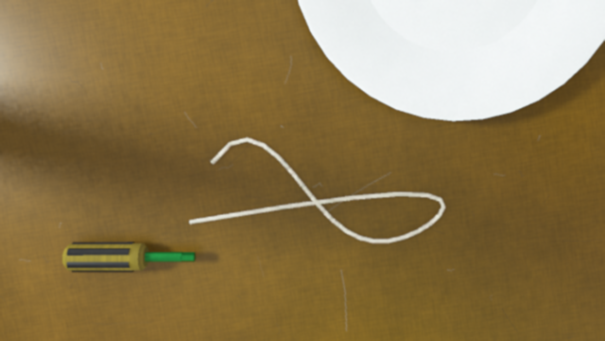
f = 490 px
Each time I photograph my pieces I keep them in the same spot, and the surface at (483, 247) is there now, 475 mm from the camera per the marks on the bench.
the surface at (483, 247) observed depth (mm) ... 475
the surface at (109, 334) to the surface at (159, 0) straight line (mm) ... 326
